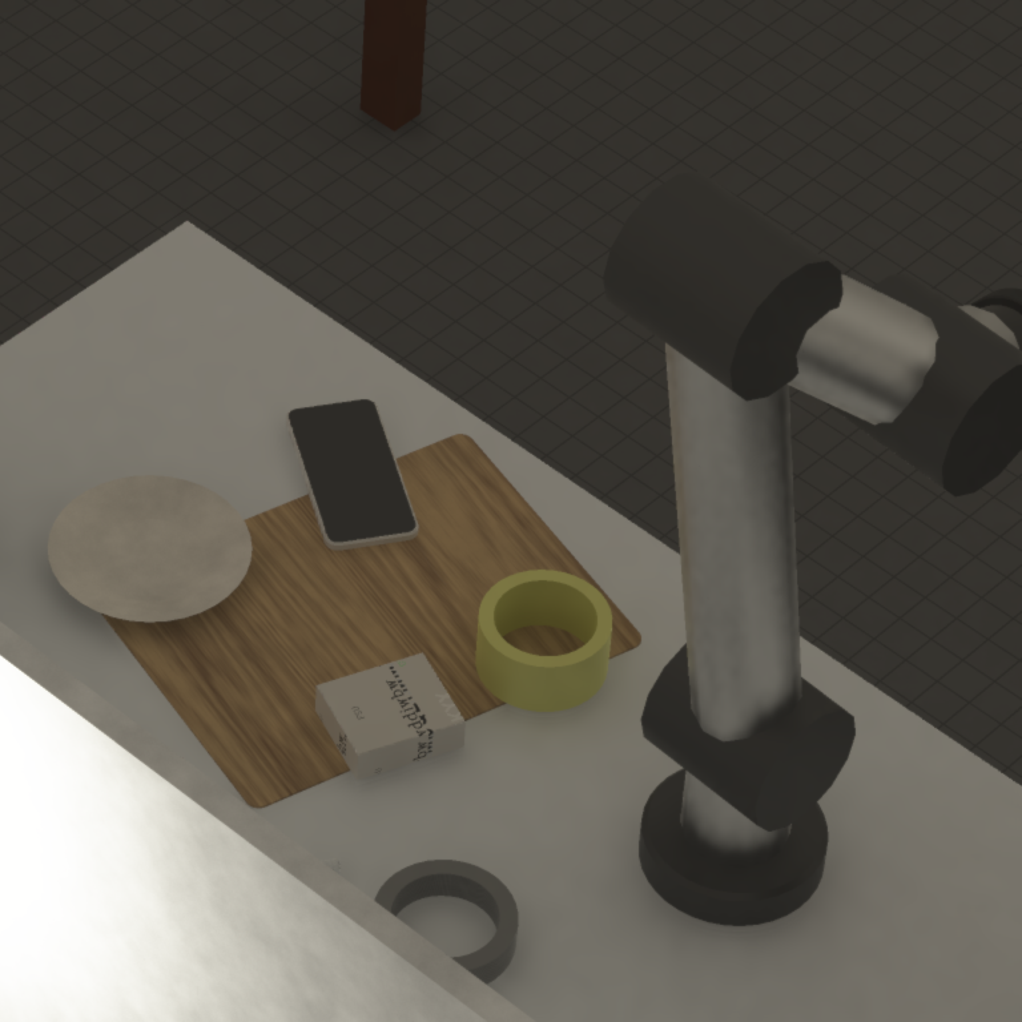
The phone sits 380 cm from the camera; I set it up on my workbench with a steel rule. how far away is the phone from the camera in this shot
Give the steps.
Depth = 380.0 cm (from the question)
No estimate is needed, so the answer is 380.0 cm.
